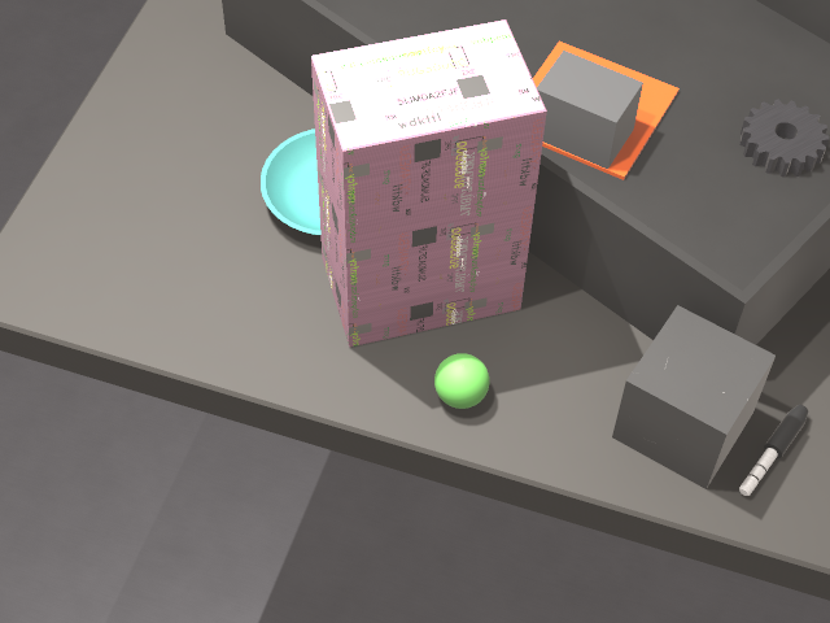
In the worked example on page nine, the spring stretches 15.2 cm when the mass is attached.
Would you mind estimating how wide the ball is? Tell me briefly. 2.7 cm or so.
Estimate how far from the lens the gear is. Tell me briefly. 85.9 cm, roughly.
